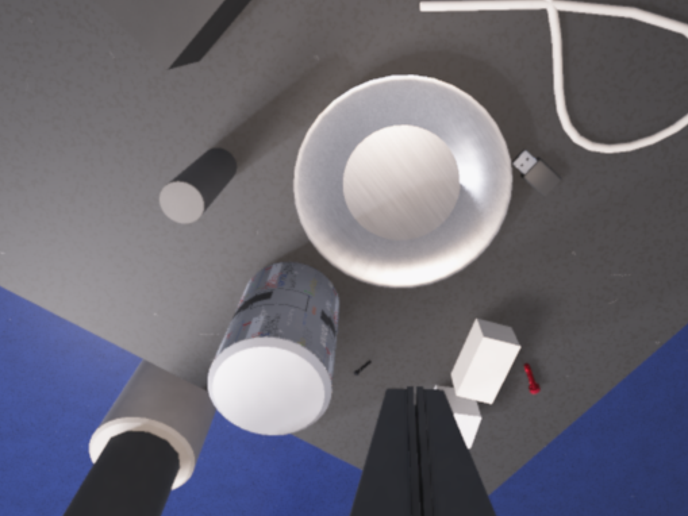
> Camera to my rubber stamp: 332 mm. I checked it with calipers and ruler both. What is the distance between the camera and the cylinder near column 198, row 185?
291 mm
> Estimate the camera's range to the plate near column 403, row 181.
359 mm
